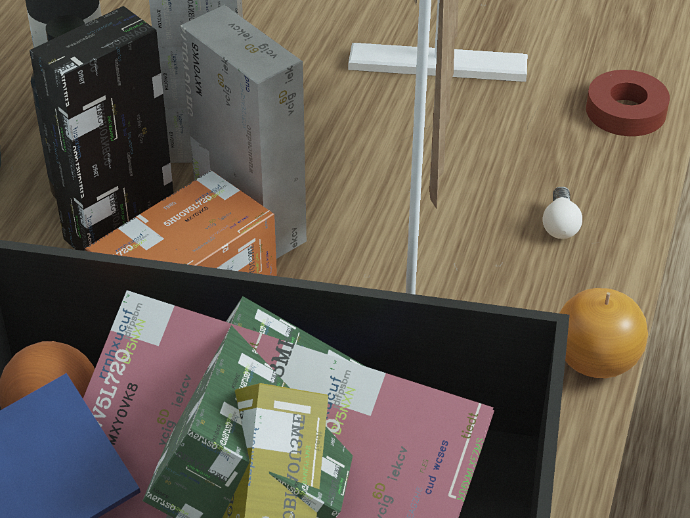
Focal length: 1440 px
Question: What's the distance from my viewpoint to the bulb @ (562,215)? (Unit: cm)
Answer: 113.4 cm

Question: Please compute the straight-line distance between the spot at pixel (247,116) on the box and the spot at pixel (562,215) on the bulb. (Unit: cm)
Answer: 26.6 cm

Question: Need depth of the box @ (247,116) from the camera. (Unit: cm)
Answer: 104.2 cm

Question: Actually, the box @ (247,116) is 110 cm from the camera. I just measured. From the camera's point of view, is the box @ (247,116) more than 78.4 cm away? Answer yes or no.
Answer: yes

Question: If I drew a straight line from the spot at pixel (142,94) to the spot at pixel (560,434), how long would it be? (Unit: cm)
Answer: 41.3 cm

